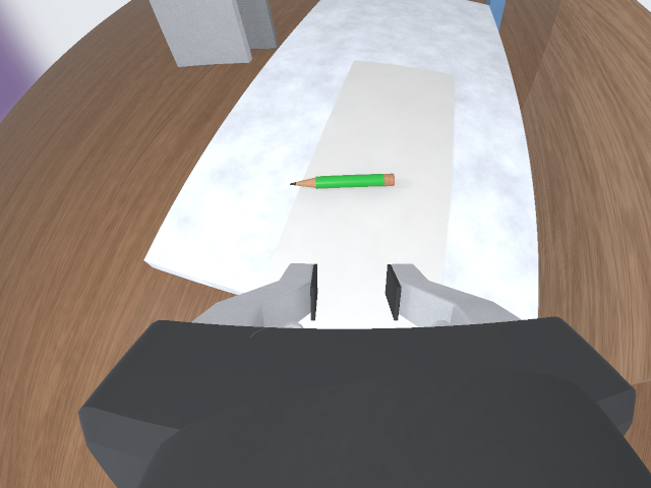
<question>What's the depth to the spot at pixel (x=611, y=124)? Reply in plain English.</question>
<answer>Roughly 0.448 m.</answer>
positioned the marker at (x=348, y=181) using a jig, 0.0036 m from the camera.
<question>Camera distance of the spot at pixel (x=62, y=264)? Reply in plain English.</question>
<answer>Roughly 1.164 m.</answer>
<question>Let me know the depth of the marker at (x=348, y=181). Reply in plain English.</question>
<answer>It looks closer to 0.409 m, so I'd double-check that 0.0036 m.</answer>
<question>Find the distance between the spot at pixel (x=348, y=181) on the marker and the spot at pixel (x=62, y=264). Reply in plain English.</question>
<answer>Close to 1.49 m.</answer>
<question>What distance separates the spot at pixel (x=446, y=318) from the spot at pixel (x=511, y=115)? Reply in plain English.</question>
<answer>0.539 m or so.</answer>
